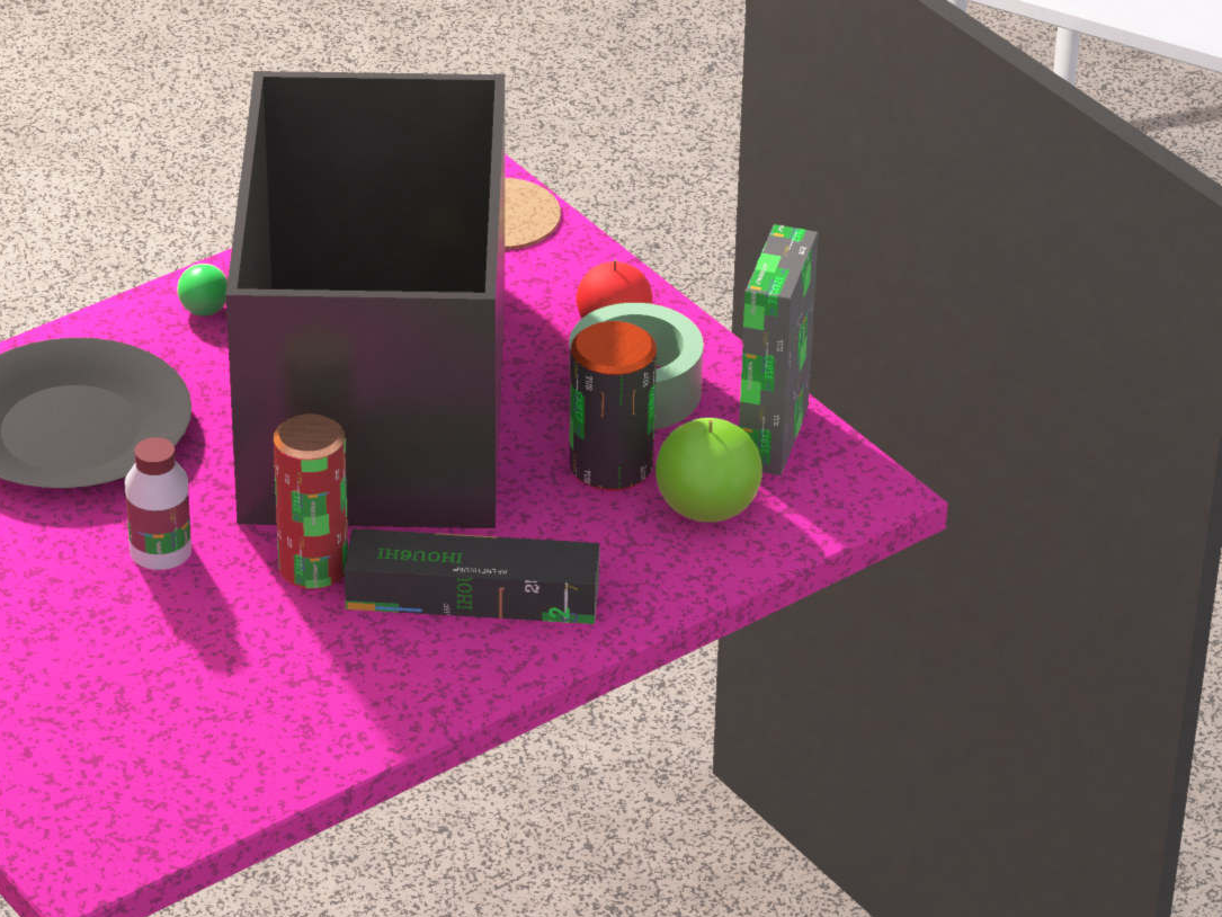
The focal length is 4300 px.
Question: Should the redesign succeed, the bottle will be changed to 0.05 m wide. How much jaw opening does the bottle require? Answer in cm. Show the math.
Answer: Distance from the camera ≈ 324.9 cm
Edge pixels: (126, 505), (188, 501)
Apparent size = √((188 - 126)² + (505 - 501)²) = 62 px
Actual size = distance from the camera · apparent size / focal length = 324.9 · 62 / 4300 = 4.7 cm
